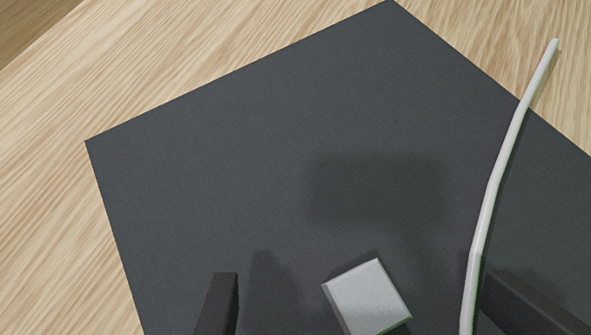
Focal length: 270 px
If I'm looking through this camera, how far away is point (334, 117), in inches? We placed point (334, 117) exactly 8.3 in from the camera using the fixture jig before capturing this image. 8.3 in
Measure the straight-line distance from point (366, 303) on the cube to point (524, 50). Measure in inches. 10.1 in
